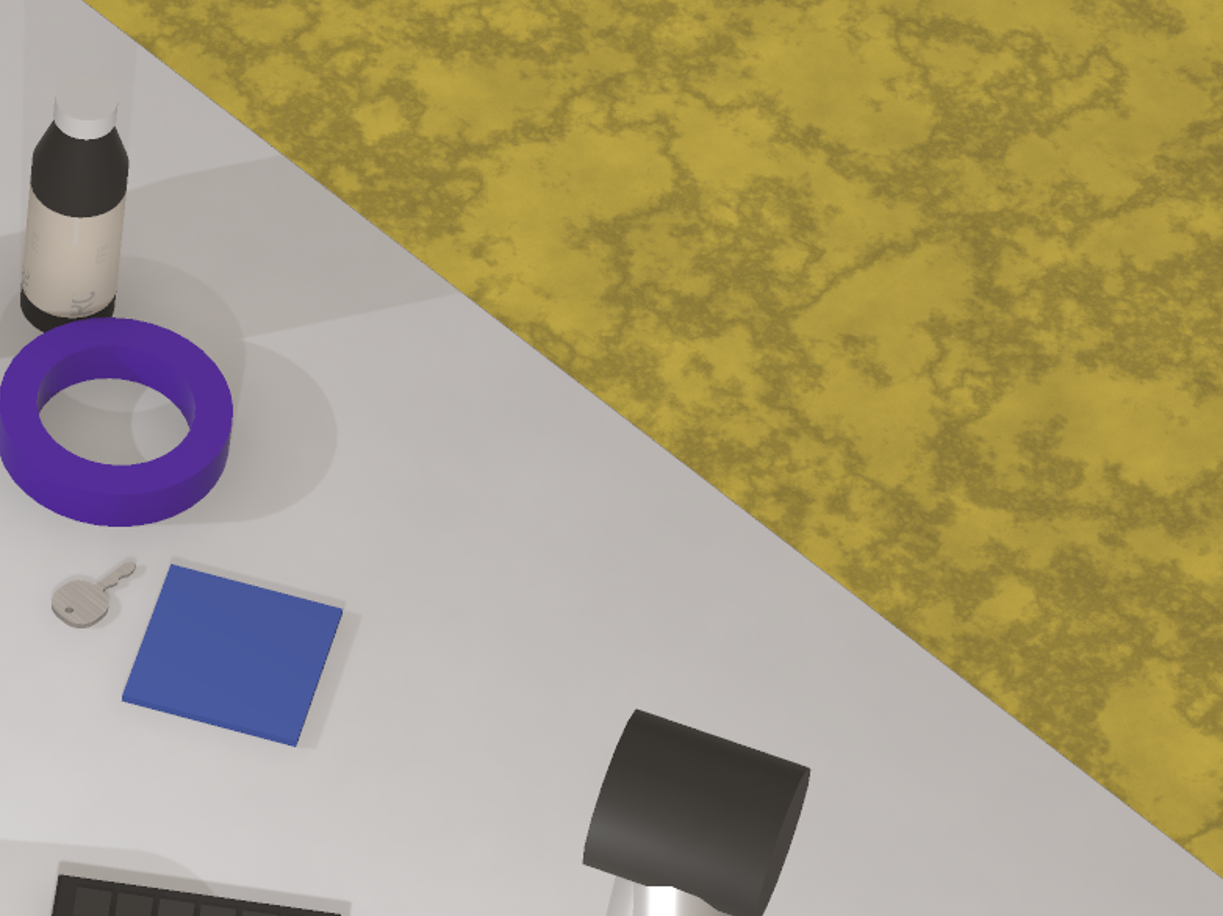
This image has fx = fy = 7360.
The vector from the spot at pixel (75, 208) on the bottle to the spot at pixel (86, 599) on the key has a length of 0.19 metres.
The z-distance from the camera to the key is 3.47 metres.
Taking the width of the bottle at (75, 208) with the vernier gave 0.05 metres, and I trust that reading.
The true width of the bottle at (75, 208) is 0.05 metres.
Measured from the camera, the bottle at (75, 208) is 3.85 metres away.
